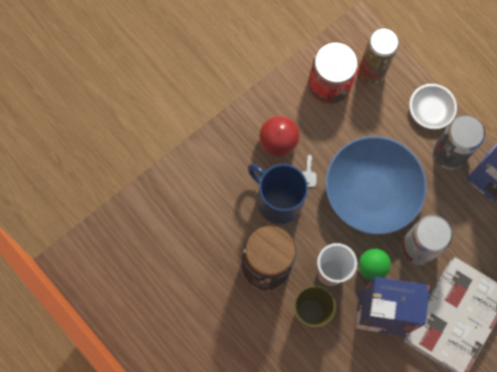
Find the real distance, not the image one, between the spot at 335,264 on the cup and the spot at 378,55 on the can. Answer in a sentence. The distance from the spot at 335,264 on the cup to the spot at 378,55 on the can is 0.38 metres.
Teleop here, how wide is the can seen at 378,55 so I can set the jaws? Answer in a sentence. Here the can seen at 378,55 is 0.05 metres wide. The true width of the can seen at 378,55 is 0.05 metres.
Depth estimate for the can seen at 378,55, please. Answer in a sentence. In camera coordinates, the can seen at 378,55 has a depth of 1.56 metres.
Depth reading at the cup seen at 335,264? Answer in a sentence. The distance between the lens and the cup seen at 335,264 is 1.6 metres.
